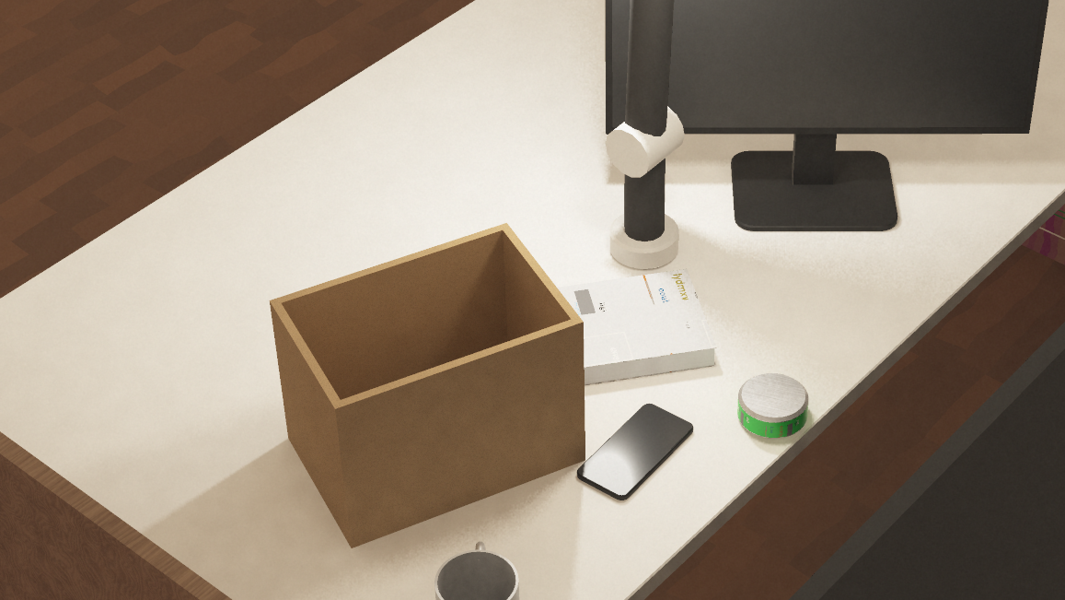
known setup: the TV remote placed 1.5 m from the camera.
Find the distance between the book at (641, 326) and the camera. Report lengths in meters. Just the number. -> 2.66
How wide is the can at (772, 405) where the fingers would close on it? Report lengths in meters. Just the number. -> 0.08
